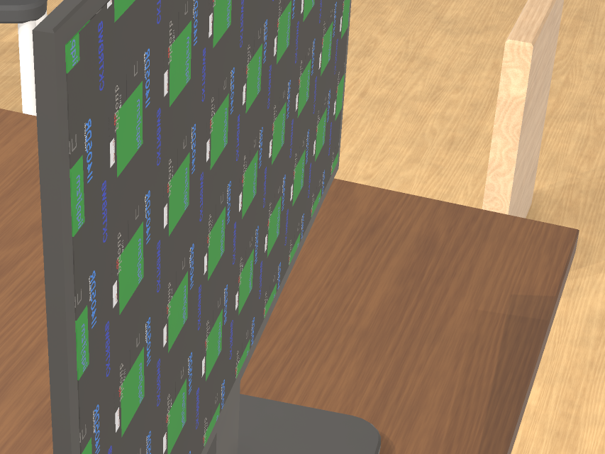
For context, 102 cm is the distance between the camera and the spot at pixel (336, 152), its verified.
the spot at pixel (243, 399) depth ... 96 cm
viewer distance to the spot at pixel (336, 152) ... 102 cm
